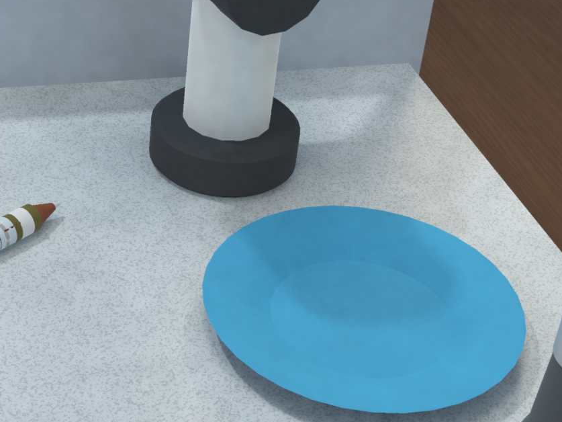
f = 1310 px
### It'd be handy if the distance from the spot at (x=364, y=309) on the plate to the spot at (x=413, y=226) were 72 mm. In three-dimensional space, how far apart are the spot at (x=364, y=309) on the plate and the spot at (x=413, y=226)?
They're about 87 mm apart.

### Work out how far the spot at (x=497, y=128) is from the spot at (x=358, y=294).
Just about 1922 mm.

